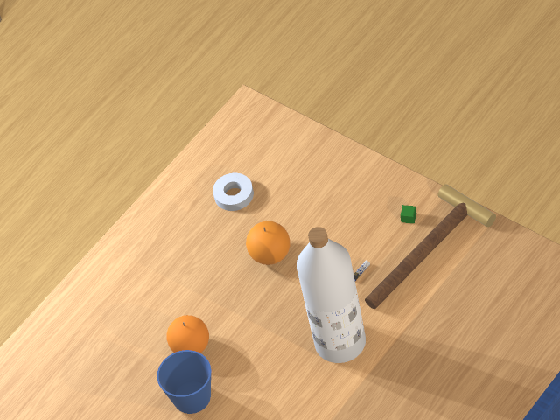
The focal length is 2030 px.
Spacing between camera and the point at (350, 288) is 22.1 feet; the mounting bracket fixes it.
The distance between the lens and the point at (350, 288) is 22.1 feet.
